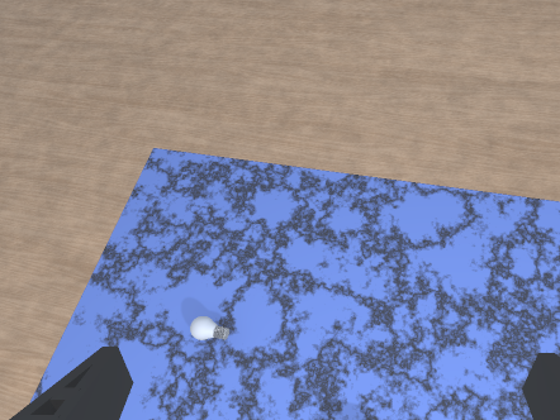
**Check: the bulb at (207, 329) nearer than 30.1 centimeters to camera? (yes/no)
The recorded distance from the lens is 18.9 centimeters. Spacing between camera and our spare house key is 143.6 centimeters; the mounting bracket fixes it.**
yes

